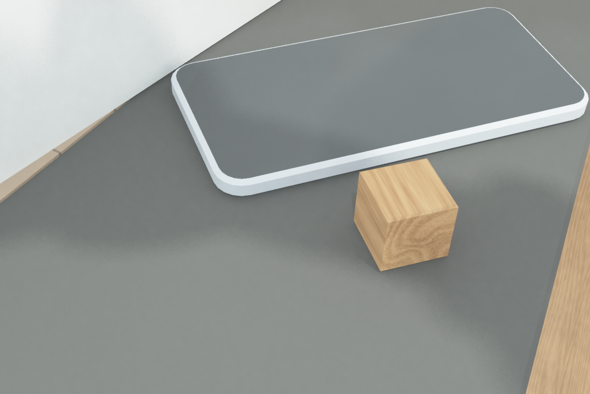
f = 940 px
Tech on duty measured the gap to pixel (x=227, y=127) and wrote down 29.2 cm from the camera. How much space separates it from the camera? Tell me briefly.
The camera is 29.2 cm from pixel (x=227, y=127).
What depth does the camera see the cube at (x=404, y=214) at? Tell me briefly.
Depth: 24.8 cm.
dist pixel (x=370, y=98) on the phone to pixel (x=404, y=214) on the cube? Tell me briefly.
Straight line: 6.8 cm.
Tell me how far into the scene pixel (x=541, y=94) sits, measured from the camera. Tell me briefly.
31.1 cm from the camera.
